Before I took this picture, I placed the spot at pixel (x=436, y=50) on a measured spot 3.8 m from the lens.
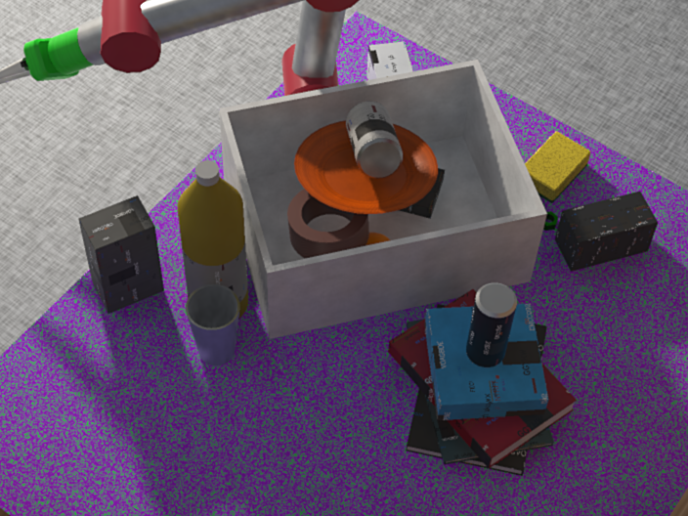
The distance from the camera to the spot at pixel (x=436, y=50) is 3.8 m.
